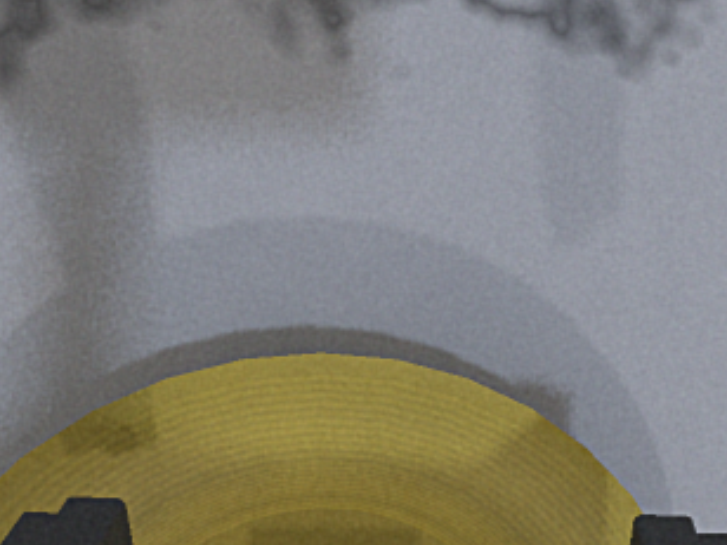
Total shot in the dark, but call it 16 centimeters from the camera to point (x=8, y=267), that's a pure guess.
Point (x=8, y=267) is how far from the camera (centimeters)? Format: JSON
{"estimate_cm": 14.8}

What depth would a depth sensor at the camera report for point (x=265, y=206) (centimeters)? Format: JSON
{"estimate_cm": 14.8}

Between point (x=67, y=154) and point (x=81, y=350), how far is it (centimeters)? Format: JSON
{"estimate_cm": 3.4}

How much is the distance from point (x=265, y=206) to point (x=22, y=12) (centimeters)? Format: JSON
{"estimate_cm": 5}

